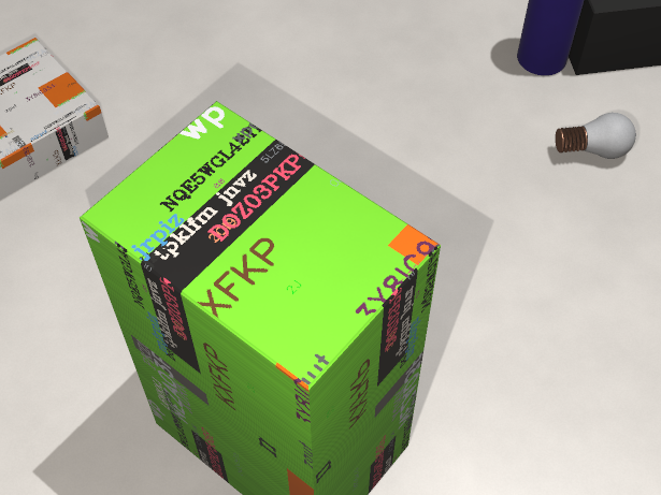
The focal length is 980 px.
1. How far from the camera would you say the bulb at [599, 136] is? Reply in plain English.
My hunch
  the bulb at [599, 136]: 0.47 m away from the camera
Measured from the camera, the bulb at [599, 136] is 0.526 m away.
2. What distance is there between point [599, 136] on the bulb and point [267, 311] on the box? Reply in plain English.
Measured in 3D, the distance from point [599, 136] on the bulb to point [267, 311] on the box is 0.293 m.
